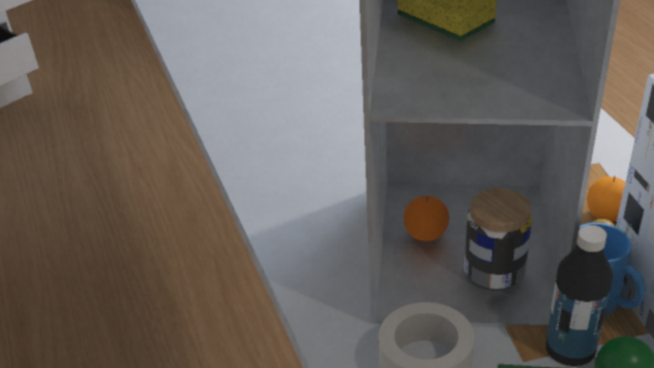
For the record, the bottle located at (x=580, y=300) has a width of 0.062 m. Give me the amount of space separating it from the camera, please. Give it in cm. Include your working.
Actual span = 6.2 cm (given)
Edges: (553, 291), (607, 300)
Span in the image = √((607 - 553)² + (300 - 291)²) = 55 px
Focal length ≈ 880 px
Depth = focal length · actual span / span in the image = 880 · 6.2 / 55 = 99.2 cm
